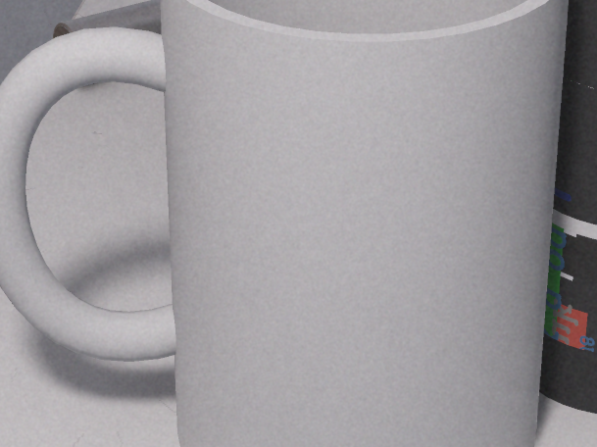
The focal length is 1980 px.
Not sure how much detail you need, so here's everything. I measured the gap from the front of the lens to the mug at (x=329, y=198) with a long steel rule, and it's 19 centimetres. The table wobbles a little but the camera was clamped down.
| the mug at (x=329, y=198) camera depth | 19 centimetres |
